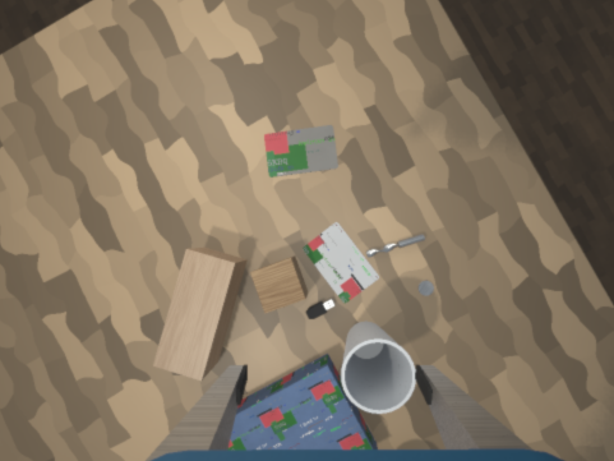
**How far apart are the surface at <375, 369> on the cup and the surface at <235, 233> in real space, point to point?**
23 cm

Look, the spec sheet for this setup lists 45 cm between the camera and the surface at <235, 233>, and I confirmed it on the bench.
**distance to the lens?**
45 cm

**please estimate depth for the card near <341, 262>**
44 cm

